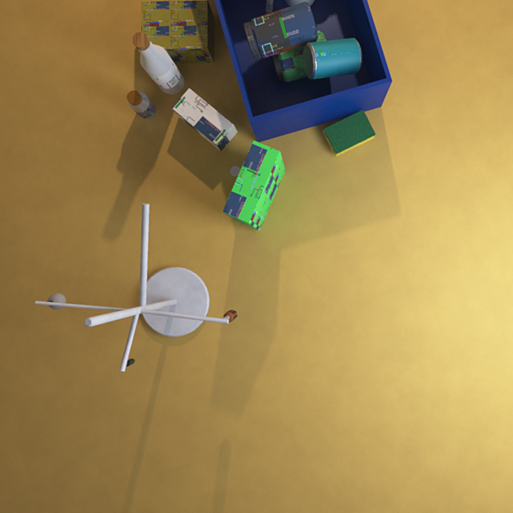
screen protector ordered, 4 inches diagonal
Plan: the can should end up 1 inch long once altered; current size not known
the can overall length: 5 inches
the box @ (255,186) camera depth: 40 inches
